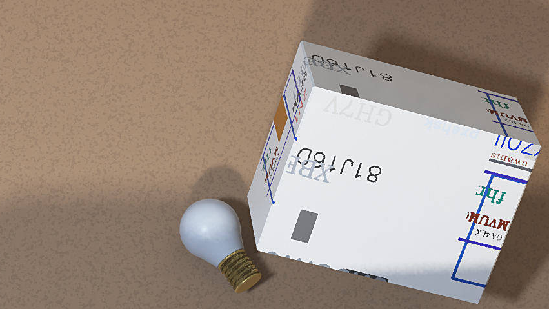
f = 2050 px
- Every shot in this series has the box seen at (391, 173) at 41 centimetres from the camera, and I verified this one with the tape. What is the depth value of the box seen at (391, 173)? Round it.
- 41 centimetres.
